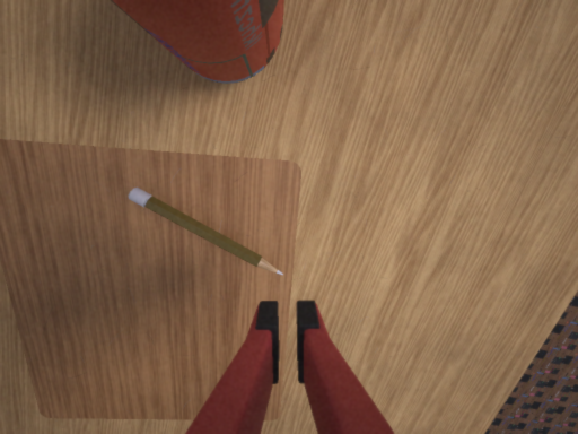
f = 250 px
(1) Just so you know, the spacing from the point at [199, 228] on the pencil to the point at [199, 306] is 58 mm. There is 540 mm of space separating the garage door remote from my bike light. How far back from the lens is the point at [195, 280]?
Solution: 162 mm.
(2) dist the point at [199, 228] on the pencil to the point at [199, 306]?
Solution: 58 mm.
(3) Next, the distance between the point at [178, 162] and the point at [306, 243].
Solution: 89 mm.
